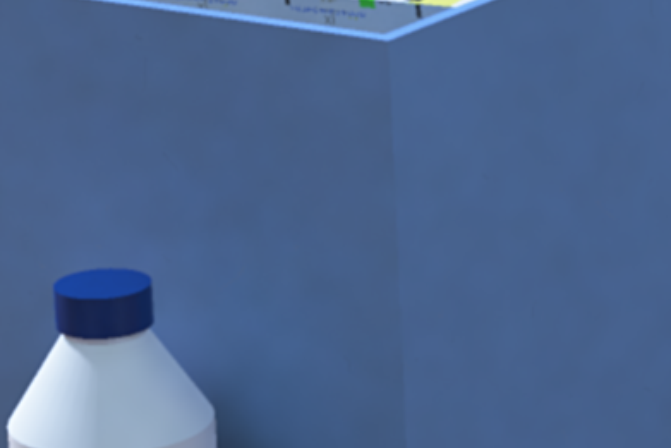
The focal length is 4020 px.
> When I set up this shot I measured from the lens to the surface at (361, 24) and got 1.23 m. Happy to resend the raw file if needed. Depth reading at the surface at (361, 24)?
1.23 m.
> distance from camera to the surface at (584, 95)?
1.12 m.
